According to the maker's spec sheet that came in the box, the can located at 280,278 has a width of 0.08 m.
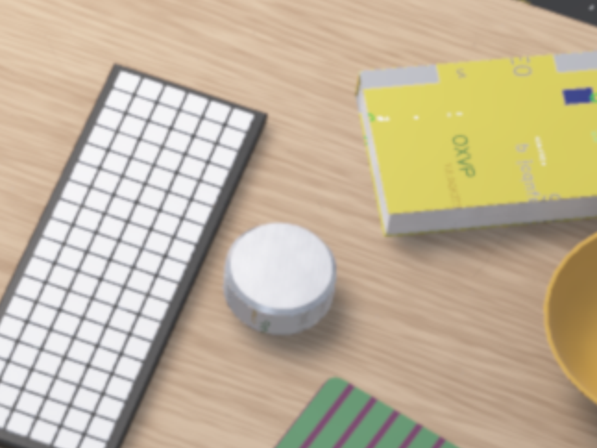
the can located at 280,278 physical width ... 0.08 m
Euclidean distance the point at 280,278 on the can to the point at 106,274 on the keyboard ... 0.13 m
